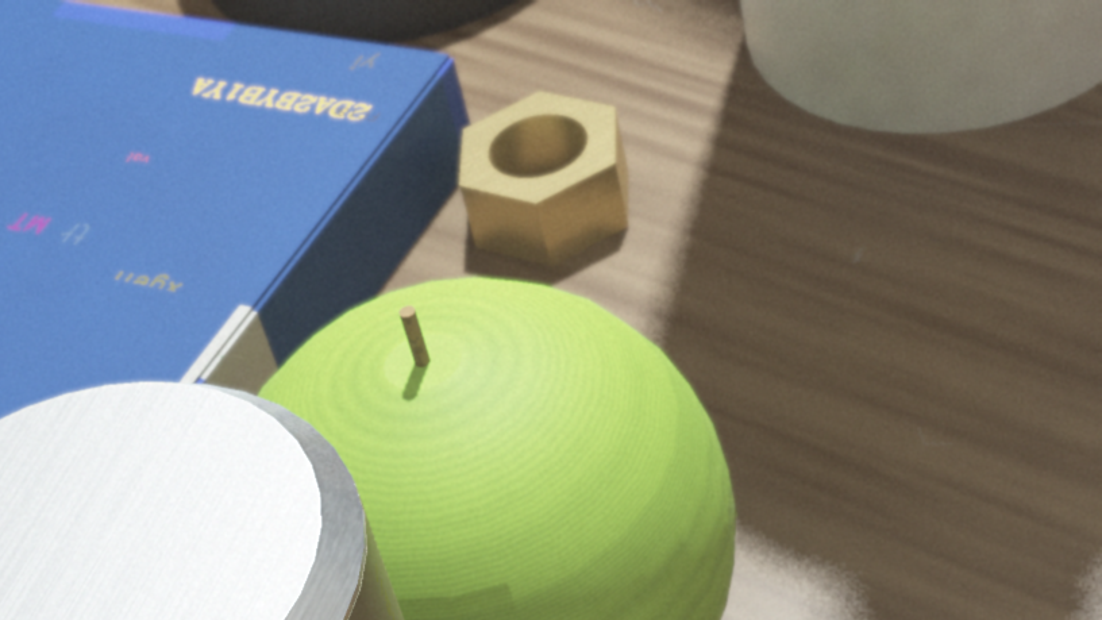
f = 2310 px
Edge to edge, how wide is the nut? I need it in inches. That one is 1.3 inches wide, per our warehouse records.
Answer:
1.3 inches.
